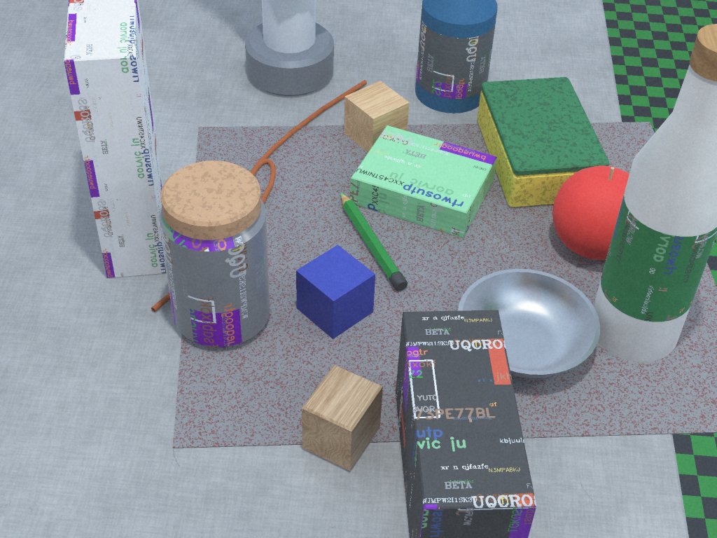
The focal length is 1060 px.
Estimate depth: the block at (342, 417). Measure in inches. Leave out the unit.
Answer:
24.3
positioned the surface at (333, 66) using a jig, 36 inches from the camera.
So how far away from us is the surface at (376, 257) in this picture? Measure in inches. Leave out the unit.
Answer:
29.6
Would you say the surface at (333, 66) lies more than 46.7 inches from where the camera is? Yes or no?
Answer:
no
